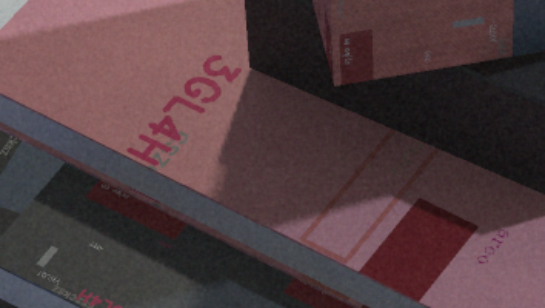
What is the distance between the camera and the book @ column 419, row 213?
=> 33.6 in
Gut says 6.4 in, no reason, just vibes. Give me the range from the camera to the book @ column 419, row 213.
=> 33.6 in
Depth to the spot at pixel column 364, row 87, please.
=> 34 in
